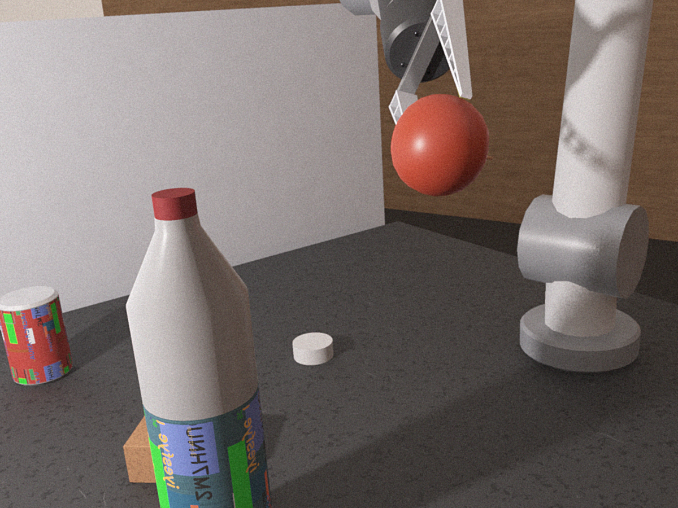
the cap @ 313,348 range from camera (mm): 898
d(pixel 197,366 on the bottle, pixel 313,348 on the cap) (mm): 416
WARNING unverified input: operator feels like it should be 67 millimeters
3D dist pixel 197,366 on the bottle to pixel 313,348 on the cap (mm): 416
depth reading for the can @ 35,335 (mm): 871
